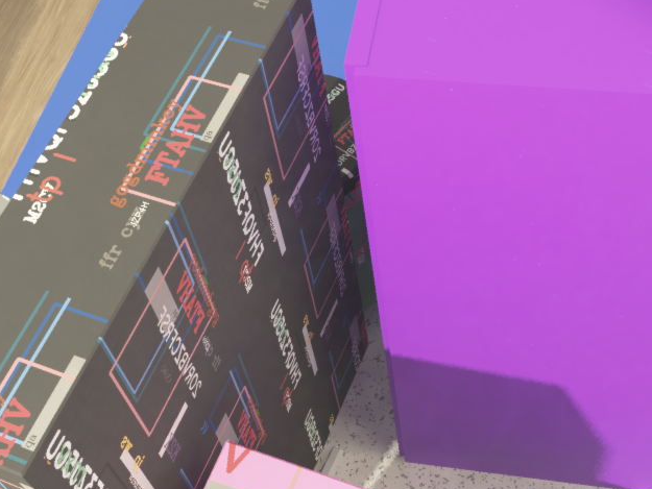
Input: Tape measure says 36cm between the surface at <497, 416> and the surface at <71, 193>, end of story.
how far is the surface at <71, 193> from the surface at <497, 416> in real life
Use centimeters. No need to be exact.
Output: 36
